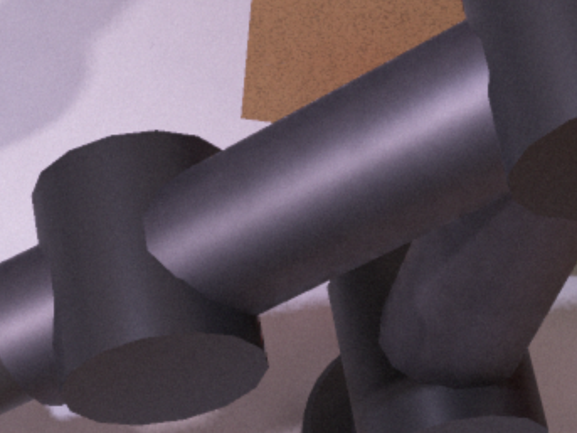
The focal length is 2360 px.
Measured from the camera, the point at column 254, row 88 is 56.4 inches away.
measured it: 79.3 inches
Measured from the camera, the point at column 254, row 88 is 79.3 inches away.
